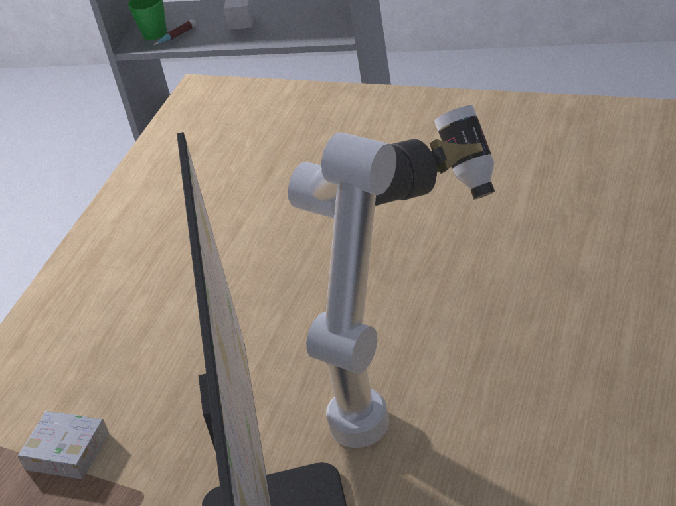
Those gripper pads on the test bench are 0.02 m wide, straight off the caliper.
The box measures 0.09 m across.
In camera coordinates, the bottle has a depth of 1.5 m.
